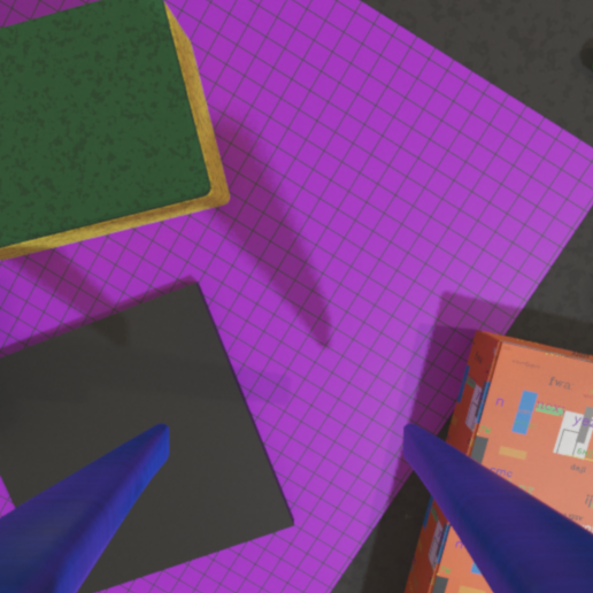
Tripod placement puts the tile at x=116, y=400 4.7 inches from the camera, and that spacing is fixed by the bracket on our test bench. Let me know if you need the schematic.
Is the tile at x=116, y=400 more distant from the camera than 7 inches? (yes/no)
No.
